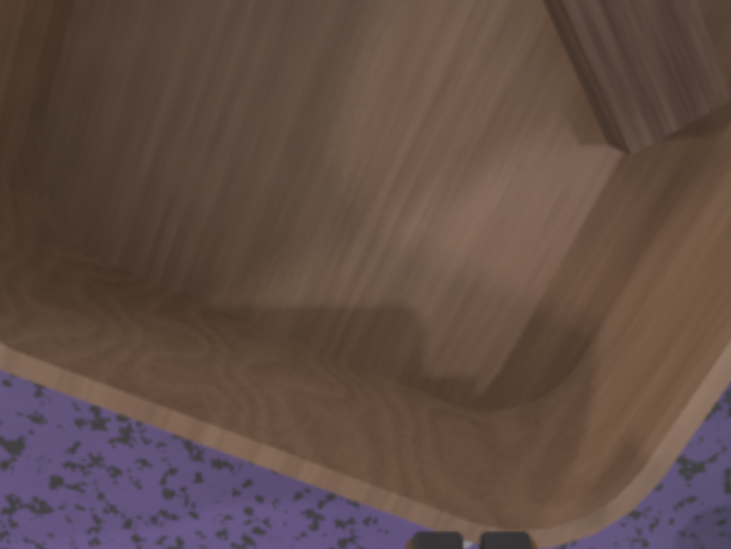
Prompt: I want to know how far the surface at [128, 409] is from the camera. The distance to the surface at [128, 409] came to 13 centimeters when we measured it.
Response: 13 centimeters.

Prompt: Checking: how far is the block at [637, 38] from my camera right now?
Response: 13.8 centimeters.

